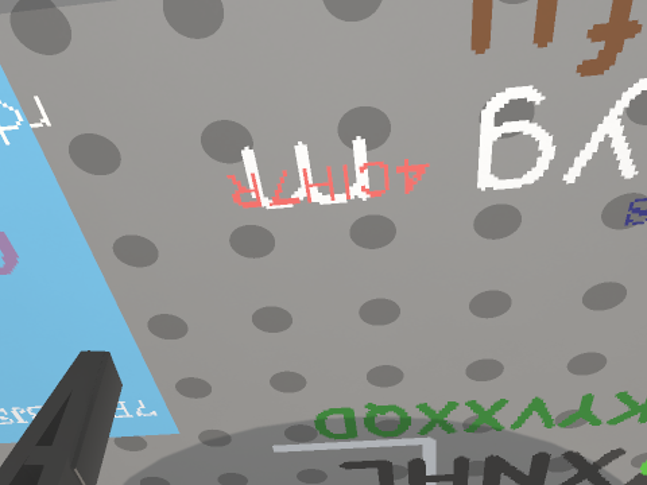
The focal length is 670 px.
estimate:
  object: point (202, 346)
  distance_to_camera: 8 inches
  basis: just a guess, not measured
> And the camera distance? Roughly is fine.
6 inches
